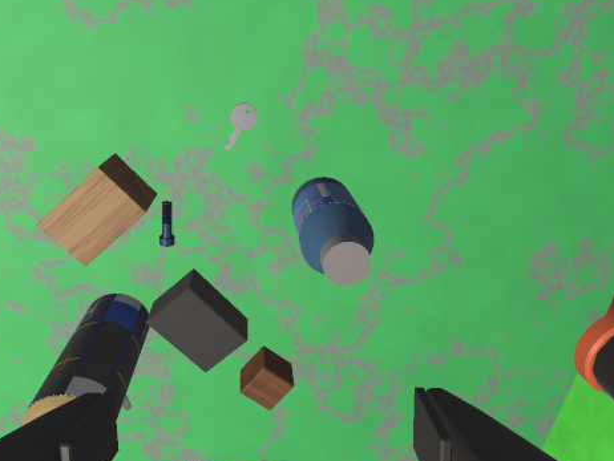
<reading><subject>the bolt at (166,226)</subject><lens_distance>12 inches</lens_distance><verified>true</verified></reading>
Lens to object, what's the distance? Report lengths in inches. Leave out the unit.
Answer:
12
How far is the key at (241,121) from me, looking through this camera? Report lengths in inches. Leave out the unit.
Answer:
11.5
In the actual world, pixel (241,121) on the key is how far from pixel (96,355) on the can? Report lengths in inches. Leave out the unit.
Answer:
6.3
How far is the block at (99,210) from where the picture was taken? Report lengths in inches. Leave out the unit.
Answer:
10.5
